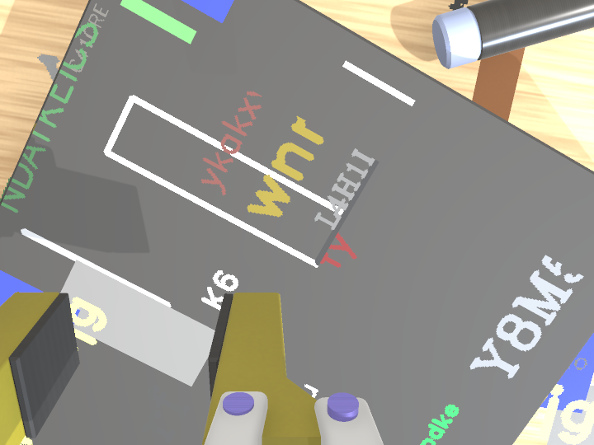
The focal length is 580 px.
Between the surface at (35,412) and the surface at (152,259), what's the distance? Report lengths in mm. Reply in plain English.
Between the surface at (35,412) and the surface at (152,259), the distance is 62 millimeters.

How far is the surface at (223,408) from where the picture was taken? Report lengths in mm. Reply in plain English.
The surface at (223,408) is at a depth of 82 millimeters.

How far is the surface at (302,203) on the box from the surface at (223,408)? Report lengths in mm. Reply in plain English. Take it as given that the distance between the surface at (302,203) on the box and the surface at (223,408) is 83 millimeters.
The direct distance between the surface at (302,203) on the box and the surface at (223,408) works out to 83 millimeters.

